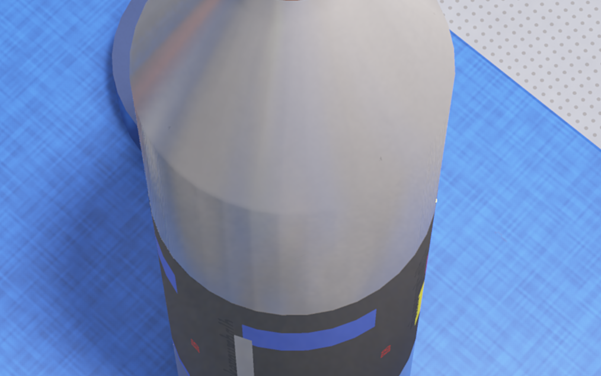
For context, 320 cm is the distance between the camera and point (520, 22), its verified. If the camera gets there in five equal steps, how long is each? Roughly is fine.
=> 64 cm
